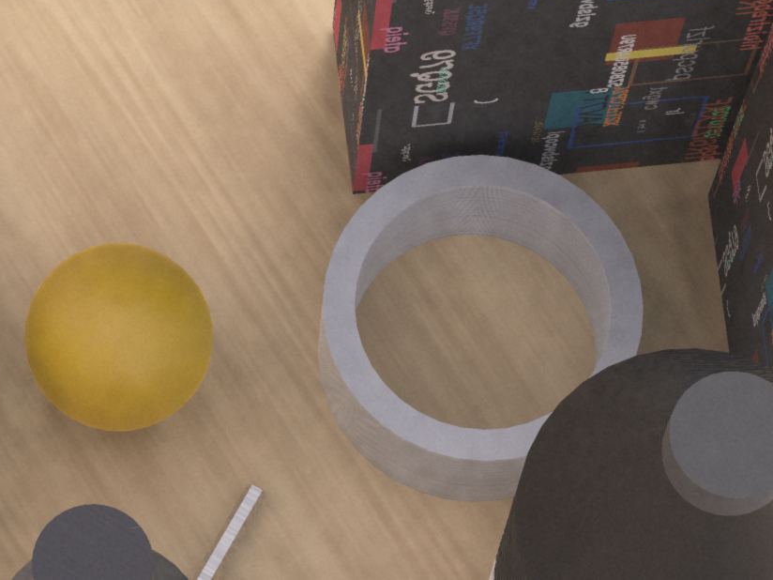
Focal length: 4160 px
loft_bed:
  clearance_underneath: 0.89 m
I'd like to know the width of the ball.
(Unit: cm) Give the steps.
Depth ≈ 123.9 cm
Opposite edges: (25, 333), (211, 340)
Span in the image = √((211 - 25)² + (340 - 333)²) = 186 px
Real span = depth × span in the image / focal length = 123.9 × 186 / 4160 = 5.5 cm
